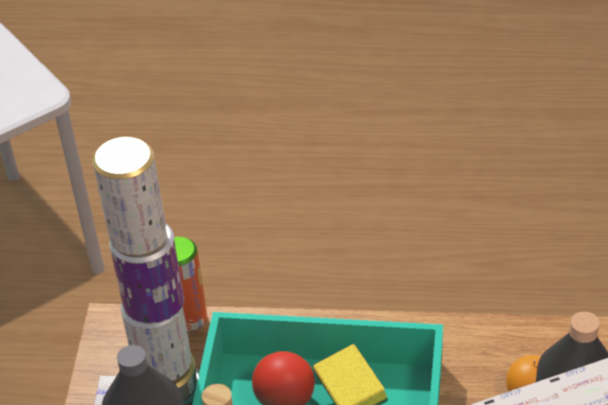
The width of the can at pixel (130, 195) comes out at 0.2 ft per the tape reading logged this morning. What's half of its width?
It works out to 0.1 ft.
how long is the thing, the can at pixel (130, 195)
The overall length of the can at pixel (130, 195) works out to 0.4 ft.
